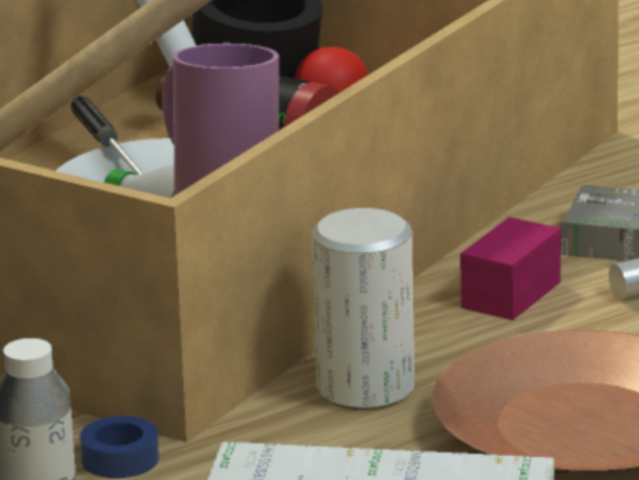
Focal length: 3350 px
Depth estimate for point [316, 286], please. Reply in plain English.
2.23 m.
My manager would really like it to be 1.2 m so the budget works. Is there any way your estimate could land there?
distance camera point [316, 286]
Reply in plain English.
Close to 2.23 m.
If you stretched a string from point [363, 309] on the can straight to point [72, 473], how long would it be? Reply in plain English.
About 0.23 m apart.
